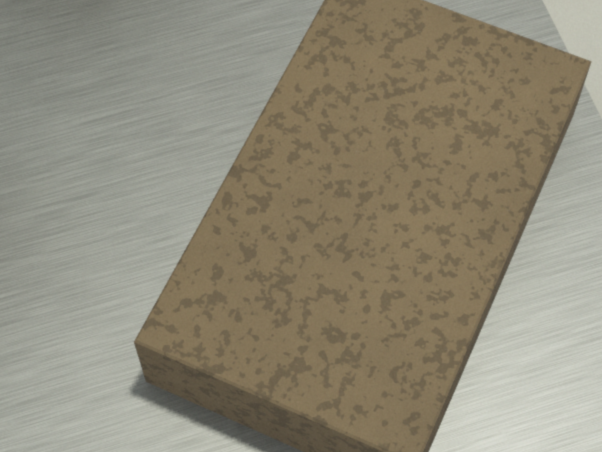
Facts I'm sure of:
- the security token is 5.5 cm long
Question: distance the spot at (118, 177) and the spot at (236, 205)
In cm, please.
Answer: 7 cm

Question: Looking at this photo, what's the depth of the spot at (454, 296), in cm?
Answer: 42 cm

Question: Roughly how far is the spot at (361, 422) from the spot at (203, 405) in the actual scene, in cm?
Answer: 6 cm

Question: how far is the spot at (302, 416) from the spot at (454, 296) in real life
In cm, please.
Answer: 6 cm

